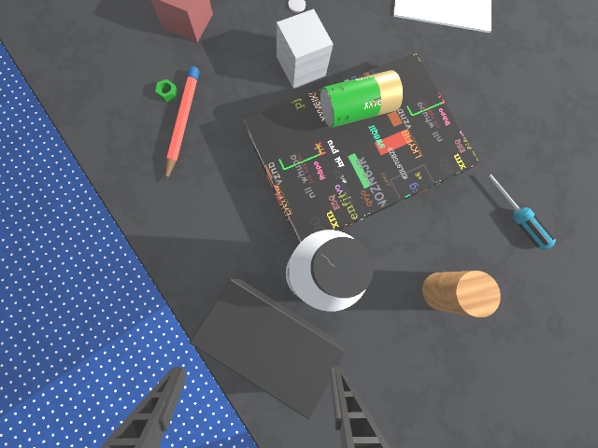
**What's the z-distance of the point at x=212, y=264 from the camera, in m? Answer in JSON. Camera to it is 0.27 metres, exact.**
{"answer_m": 0.27}

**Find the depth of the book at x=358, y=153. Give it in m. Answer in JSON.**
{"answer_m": 0.272}

